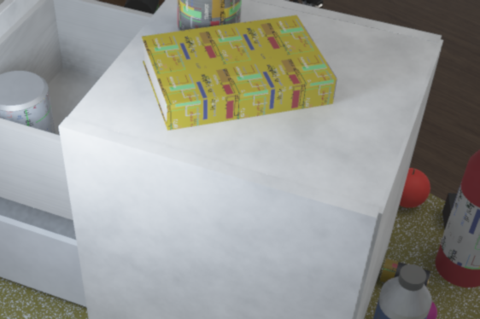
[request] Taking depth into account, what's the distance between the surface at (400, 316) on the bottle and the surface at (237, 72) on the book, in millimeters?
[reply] approx. 360 millimetres
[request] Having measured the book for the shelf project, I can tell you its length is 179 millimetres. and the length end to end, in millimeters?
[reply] 179 millimetres
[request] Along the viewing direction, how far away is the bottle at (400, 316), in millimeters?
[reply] approx. 934 millimetres
